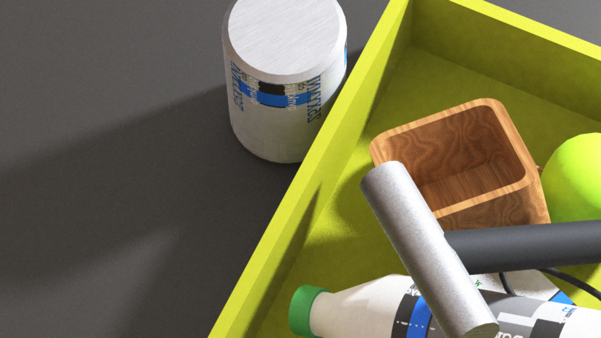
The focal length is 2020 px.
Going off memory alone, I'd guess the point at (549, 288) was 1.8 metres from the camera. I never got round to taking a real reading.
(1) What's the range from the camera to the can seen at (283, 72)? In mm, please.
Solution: 1178 mm.
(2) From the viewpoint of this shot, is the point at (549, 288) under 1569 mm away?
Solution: Yes.
